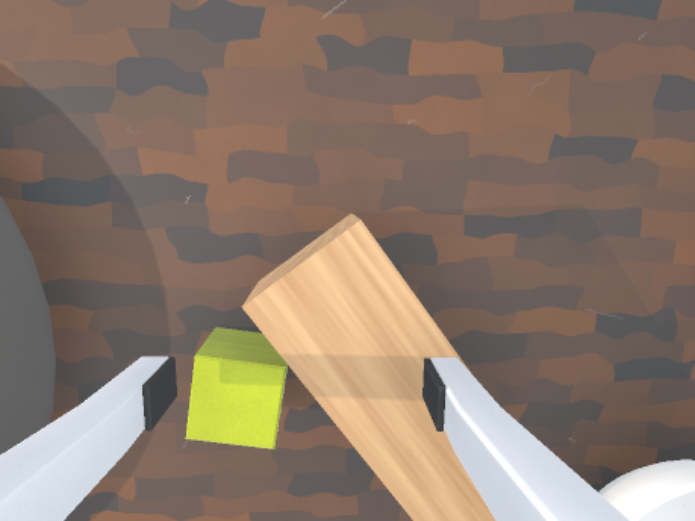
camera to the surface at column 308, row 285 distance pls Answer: around 13.2 cm
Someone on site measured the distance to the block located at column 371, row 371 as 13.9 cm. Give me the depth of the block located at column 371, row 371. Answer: 13.9 cm
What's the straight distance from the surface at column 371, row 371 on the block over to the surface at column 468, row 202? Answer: around 7.9 cm
